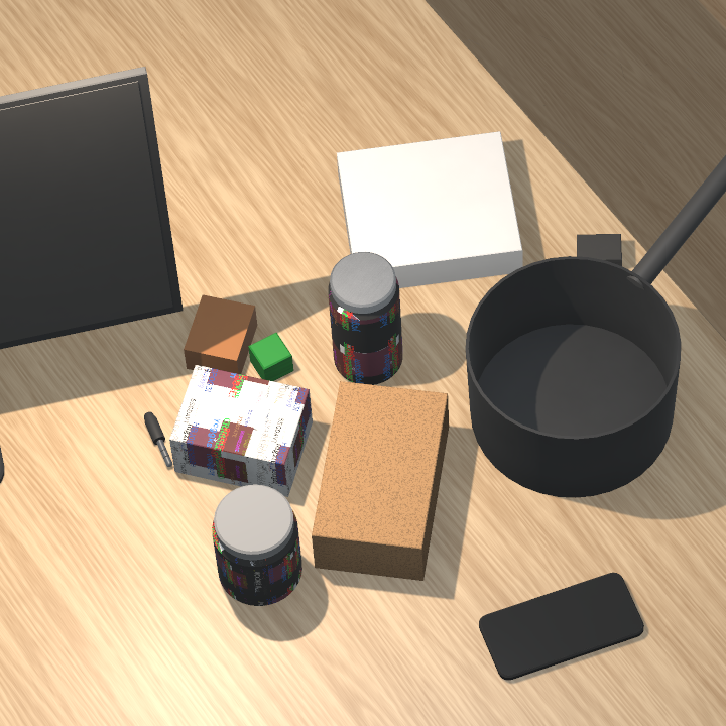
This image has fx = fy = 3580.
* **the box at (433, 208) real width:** 0.16 meters
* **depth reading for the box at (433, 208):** 3.51 meters
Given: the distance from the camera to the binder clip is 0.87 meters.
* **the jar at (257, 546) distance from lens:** 3.25 meters
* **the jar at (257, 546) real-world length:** 0.12 meters
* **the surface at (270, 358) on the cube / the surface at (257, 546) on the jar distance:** 0.25 meters
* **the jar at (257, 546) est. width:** 0.08 meters
